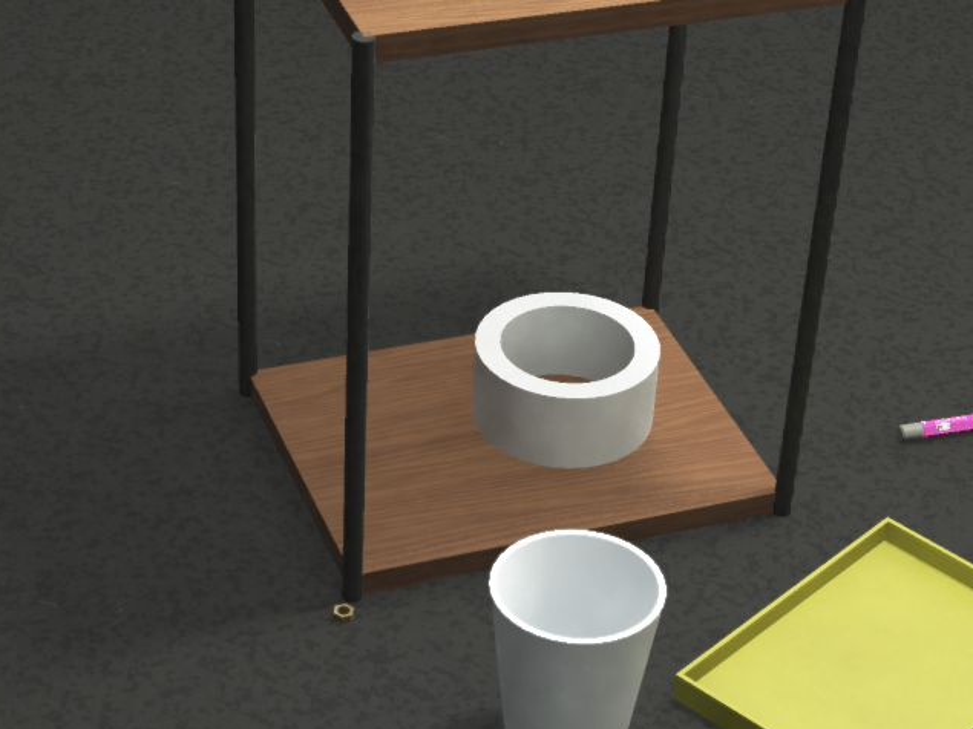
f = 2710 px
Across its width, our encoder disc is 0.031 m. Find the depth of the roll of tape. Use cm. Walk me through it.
Real size ≈ 10.0 cm
Edge pixels: (474, 375), (655, 385)
Apparent size = sqrt((655 - 474)^2 + (385 - 375)^2) = 181 px
Distance = focal length * real size / apparent size = 2710 * 10.0 / 181 = 149.7 cm
